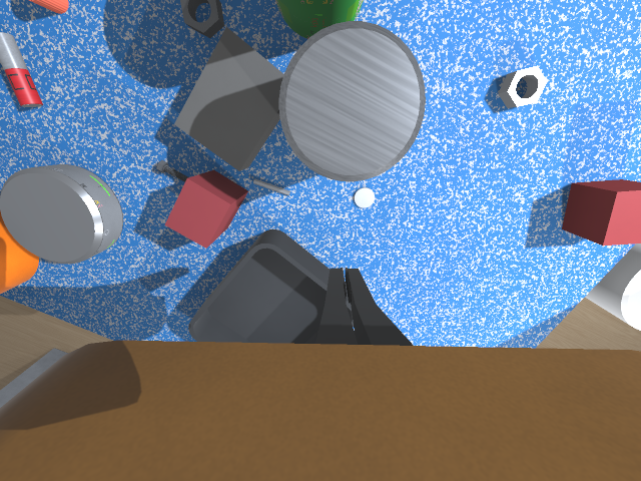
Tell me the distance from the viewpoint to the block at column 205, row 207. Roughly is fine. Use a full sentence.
Relative to the camera, the block at column 205, row 207 sits at a depth of 22 cm.
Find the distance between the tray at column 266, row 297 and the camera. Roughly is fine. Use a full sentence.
The tray at column 266, row 297 has a depth from the camera of 30 cm.
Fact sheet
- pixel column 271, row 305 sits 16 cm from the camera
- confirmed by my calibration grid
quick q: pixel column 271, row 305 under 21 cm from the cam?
yes
